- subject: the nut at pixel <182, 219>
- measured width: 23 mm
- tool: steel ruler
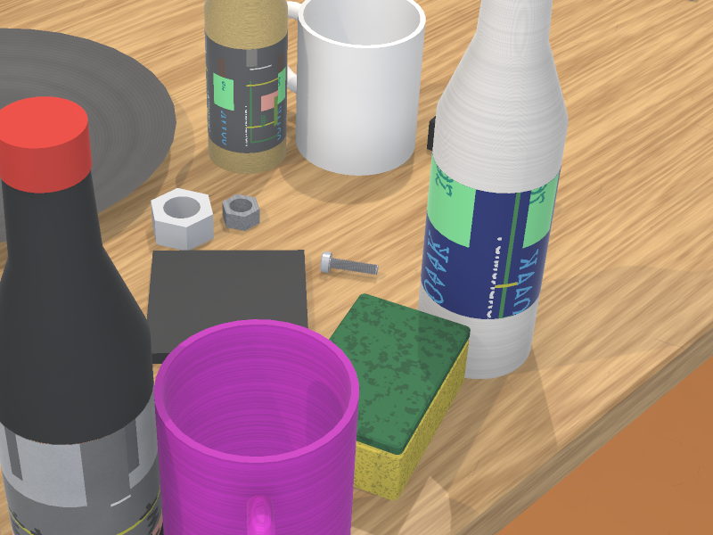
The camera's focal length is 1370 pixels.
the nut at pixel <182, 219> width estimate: 23 mm.
